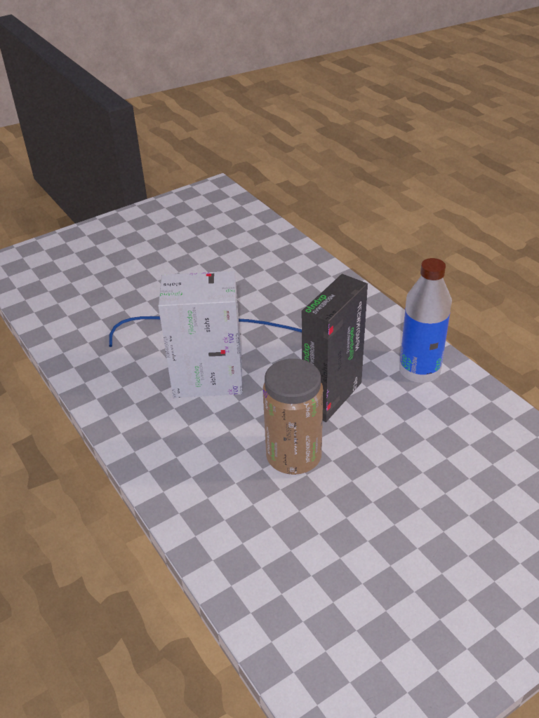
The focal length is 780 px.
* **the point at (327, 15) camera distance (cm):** 354.6
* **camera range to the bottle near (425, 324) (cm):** 99.6
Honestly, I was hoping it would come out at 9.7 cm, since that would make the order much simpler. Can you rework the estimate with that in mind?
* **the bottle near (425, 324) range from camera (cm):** 99.6
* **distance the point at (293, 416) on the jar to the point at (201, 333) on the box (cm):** 18.3
